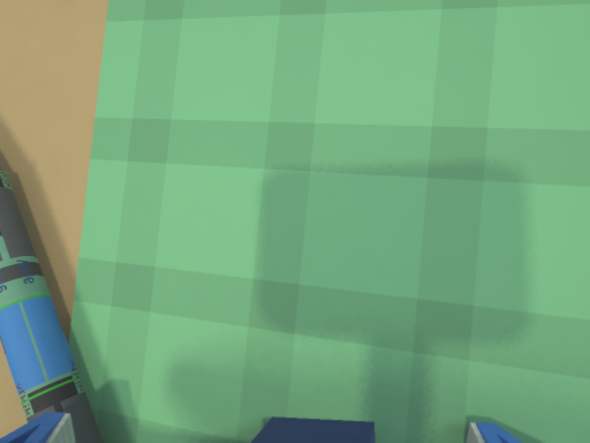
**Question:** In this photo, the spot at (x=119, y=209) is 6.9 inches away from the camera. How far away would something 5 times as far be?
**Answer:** 34.5 inches

